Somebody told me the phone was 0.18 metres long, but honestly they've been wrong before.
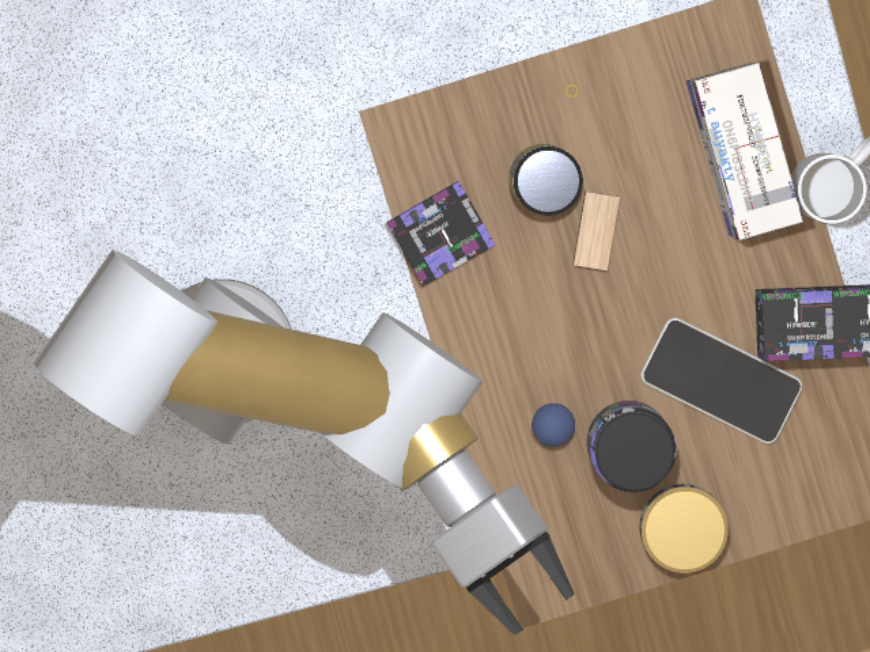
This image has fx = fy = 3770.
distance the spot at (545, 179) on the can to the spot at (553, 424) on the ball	0.25 metres.
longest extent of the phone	0.15 metres.
